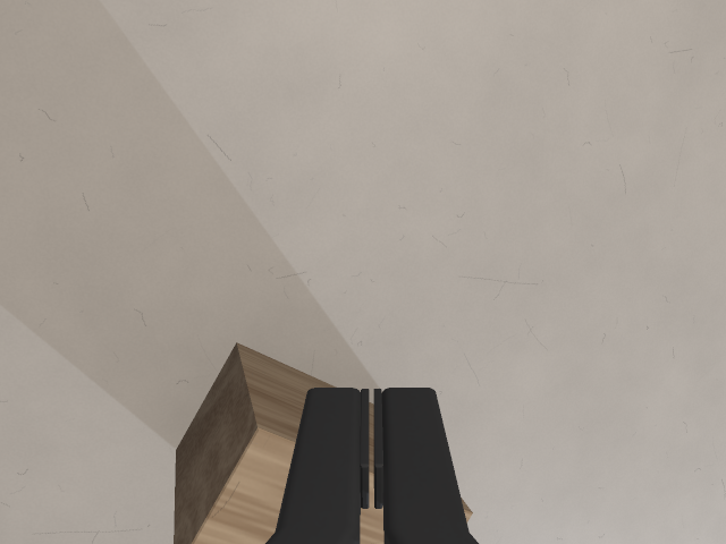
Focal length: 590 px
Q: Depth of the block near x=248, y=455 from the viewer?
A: Around 142 millimeters
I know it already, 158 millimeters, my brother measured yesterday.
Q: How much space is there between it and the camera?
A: 158 millimeters
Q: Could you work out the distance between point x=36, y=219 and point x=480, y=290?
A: Around 166 millimeters
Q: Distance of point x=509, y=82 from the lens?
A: Around 228 millimeters
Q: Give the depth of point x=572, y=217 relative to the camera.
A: Around 250 millimeters
